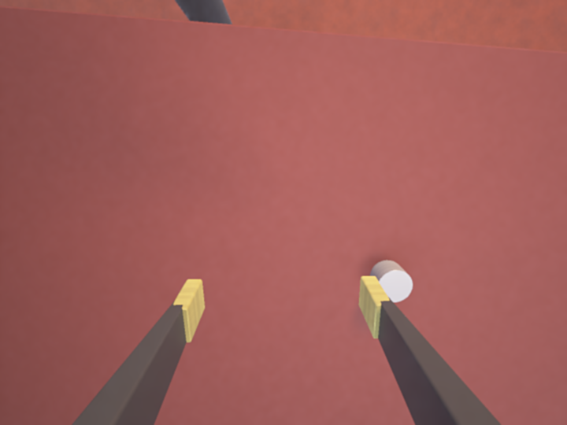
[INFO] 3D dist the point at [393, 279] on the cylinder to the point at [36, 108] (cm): 37
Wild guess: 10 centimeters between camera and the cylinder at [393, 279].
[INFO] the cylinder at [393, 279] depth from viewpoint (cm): 29
